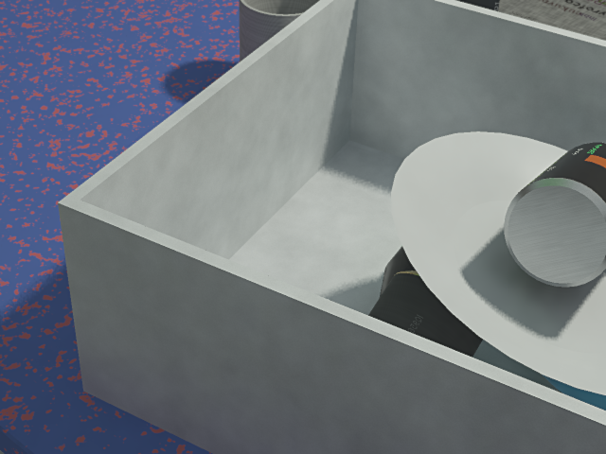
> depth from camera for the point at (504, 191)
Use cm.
82 centimeters.
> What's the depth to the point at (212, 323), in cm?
67.6 centimeters.
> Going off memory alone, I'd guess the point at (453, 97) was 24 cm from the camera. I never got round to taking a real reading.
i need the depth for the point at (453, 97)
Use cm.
97.3 centimeters.
